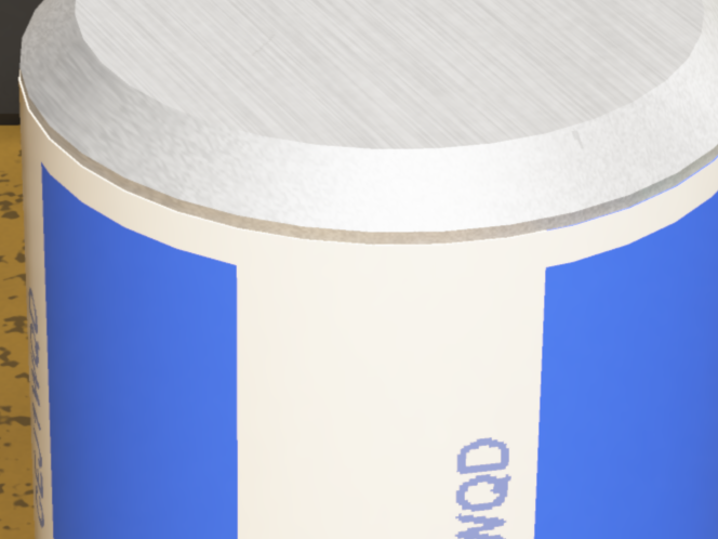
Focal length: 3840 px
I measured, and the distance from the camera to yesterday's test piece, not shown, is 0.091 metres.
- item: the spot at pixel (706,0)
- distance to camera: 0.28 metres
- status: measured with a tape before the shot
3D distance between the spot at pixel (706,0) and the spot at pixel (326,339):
0.04 metres
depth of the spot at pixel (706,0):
0.28 metres
